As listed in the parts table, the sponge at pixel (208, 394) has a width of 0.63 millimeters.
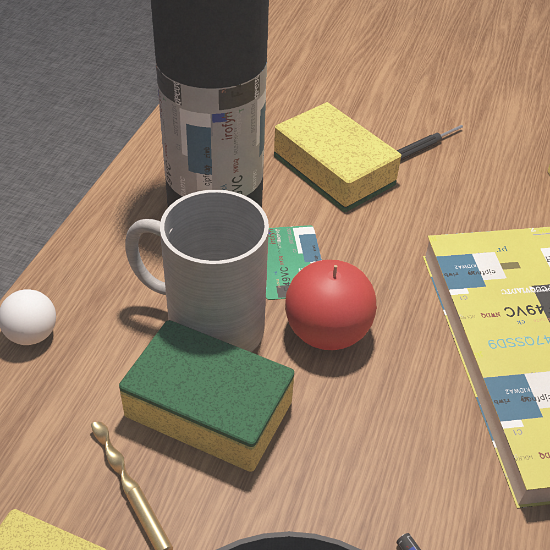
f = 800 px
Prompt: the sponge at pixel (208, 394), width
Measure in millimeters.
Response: About 77 millimeters, going by the photo. Is 0.63 millimeters a typo?

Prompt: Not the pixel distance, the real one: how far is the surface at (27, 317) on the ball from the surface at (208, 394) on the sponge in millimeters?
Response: 154 millimeters.

